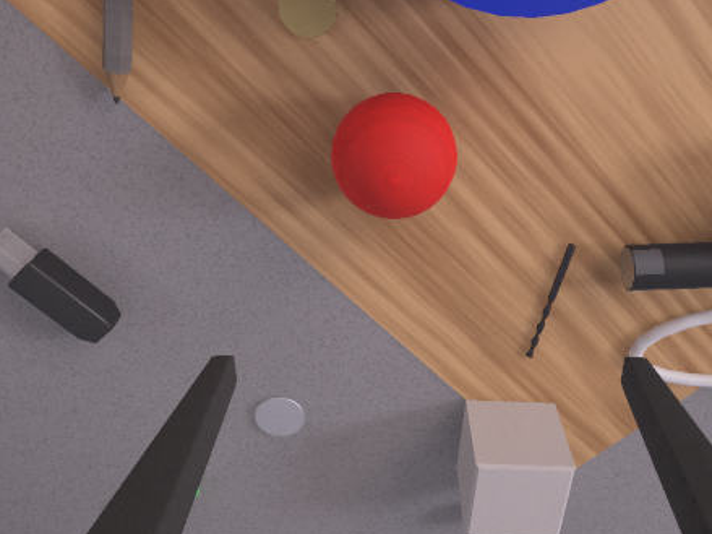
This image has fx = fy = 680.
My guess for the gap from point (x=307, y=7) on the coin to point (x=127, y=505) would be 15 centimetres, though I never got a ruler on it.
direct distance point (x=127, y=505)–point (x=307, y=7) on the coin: 18 centimetres
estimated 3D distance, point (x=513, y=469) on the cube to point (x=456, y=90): 15 centimetres
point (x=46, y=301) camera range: 27 centimetres
